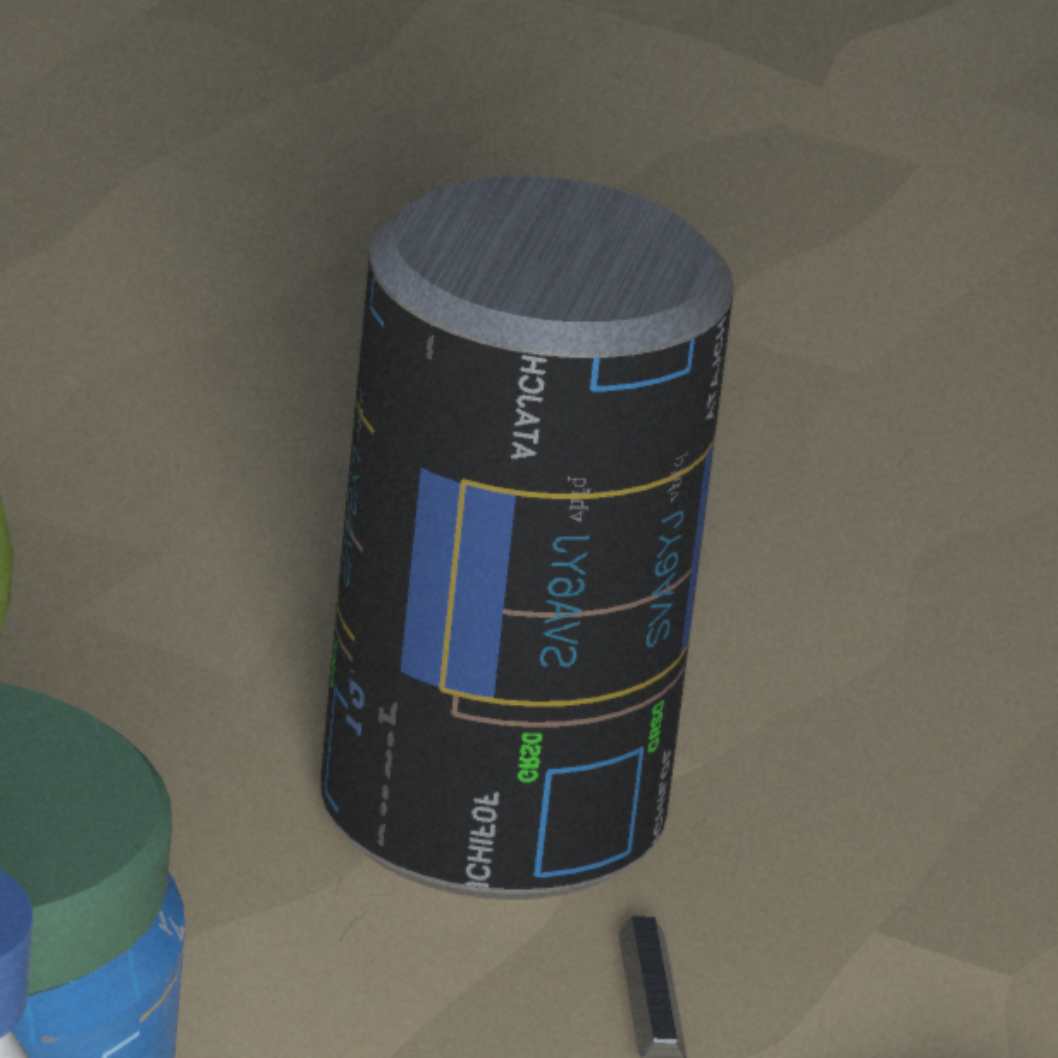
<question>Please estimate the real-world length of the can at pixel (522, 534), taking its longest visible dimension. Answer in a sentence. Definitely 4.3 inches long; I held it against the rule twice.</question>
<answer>The longest visible dimension of the can at pixel (522, 534) is 4.3 inches.</answer>
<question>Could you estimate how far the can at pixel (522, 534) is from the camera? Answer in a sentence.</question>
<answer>Seen from the camera, the can at pixel (522, 534) lies at a depth of 34.5 inches.</answer>
